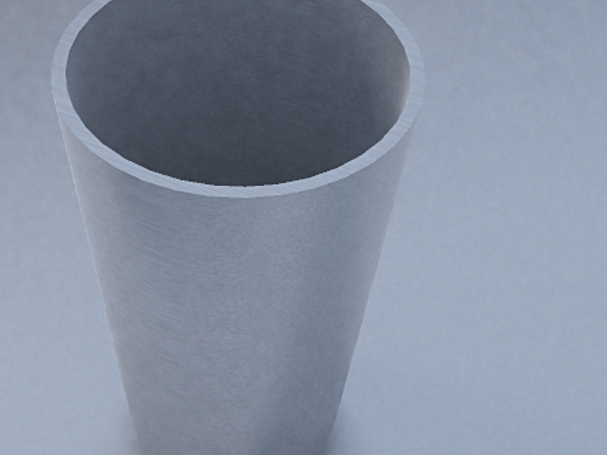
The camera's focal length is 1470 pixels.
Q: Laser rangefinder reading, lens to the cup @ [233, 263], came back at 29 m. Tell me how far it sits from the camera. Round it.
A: It looks closer to 29 cm, so I'd double-check that 29 m.
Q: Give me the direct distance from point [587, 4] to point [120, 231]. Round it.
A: approx. 27 cm
